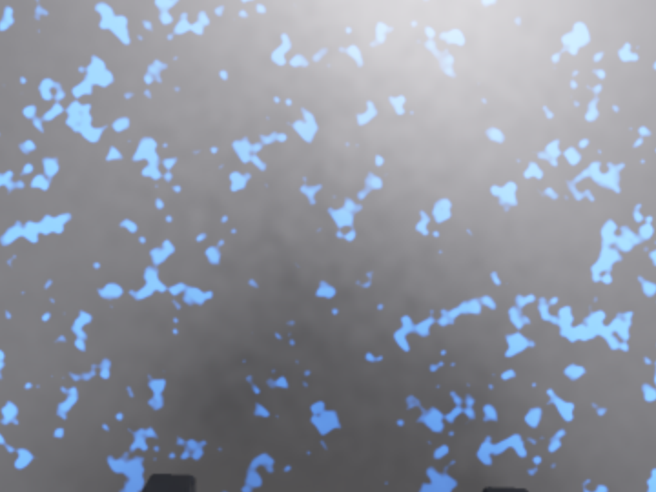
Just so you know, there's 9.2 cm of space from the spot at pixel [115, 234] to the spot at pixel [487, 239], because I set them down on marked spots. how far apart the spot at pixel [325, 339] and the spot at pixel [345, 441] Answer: I get 2.7 cm.
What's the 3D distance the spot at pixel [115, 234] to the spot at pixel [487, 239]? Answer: 9.2 cm, going by the figure you gave.
